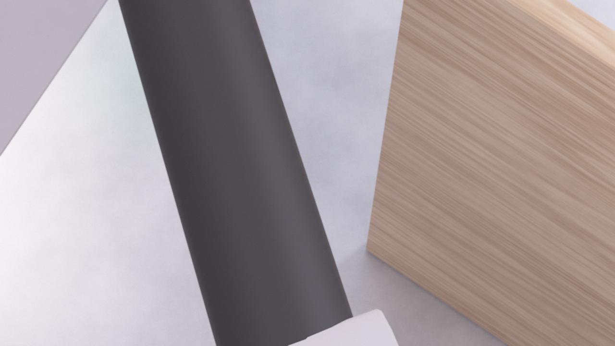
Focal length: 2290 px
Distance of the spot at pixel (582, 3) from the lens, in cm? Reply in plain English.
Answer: The depth is 162.8 cm.
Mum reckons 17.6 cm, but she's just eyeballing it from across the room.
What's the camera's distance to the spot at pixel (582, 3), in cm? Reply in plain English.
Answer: The depth is 162.8 cm.
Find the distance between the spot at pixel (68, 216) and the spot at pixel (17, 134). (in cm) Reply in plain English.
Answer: Roughly 7 cm.
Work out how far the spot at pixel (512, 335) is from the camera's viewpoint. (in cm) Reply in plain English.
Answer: About 153 cm.
